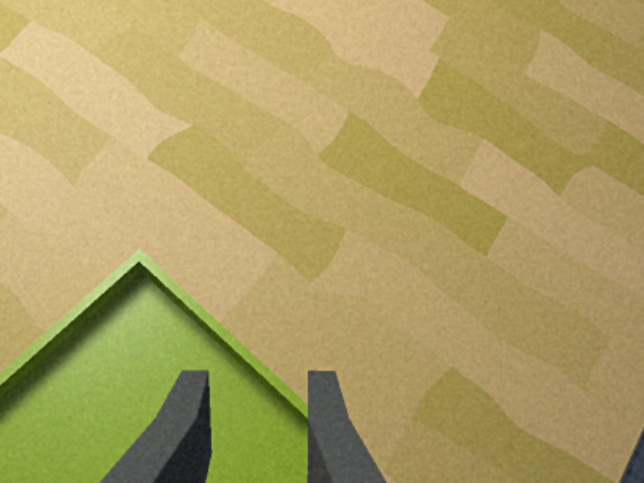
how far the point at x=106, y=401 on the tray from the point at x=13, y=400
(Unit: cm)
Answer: about 5cm
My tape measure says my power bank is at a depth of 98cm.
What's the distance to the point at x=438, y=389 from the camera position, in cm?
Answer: about 47cm
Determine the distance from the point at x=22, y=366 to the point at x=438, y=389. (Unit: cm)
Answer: about 23cm
